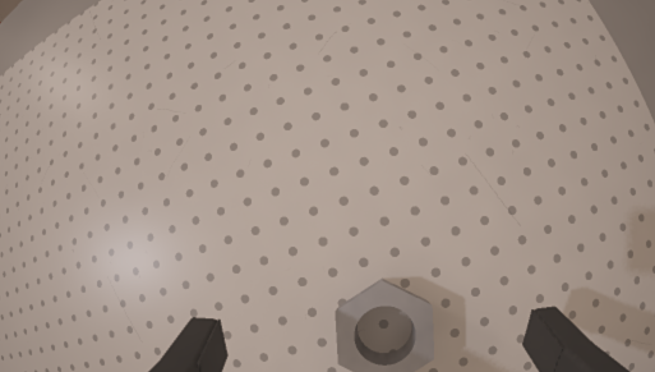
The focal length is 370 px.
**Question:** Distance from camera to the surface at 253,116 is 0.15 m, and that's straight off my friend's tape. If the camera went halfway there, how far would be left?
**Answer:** 0.075 m.

